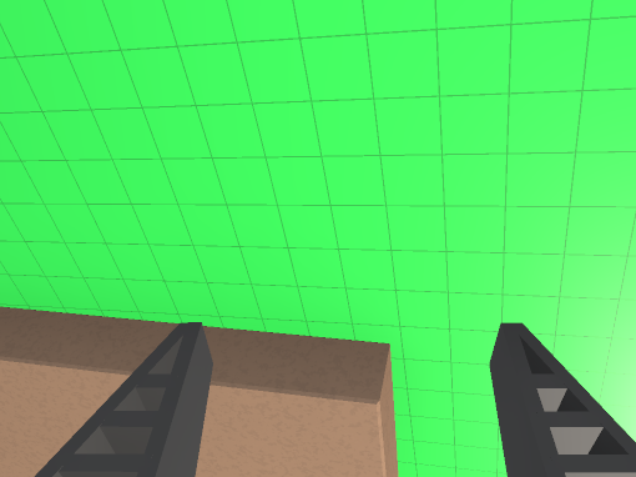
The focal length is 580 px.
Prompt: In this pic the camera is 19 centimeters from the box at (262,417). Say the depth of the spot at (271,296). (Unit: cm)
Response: 18.8 cm.

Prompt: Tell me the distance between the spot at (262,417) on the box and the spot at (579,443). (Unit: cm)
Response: 10 cm.

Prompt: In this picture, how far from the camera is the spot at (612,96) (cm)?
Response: 12.2 cm.

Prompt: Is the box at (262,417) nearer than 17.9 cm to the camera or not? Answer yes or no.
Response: No.

